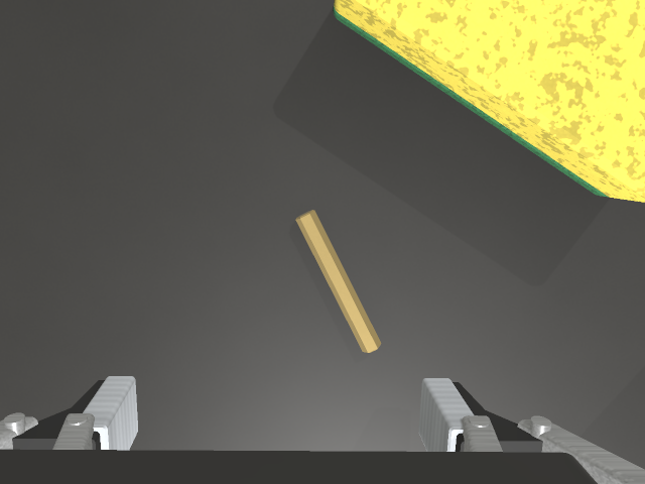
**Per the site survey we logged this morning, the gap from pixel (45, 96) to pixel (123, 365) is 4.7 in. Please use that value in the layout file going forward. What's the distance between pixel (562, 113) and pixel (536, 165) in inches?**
1.8

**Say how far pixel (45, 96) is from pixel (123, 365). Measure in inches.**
4.7

